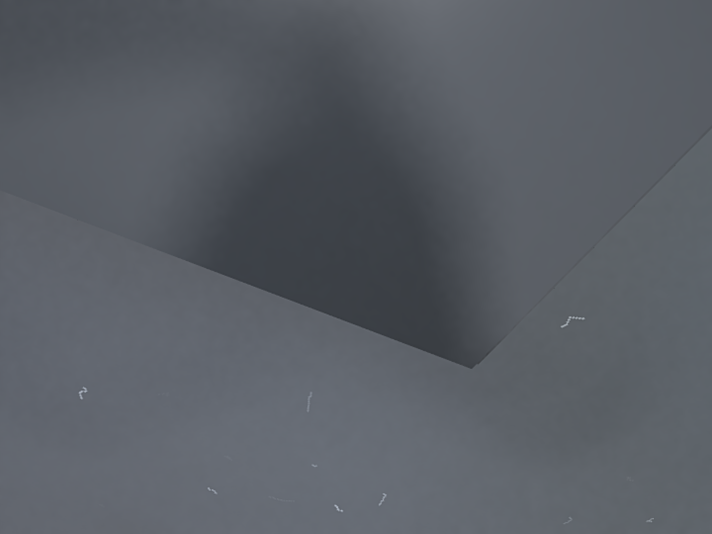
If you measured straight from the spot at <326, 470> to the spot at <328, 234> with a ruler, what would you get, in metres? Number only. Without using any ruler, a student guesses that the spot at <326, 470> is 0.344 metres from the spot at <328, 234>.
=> 0.088
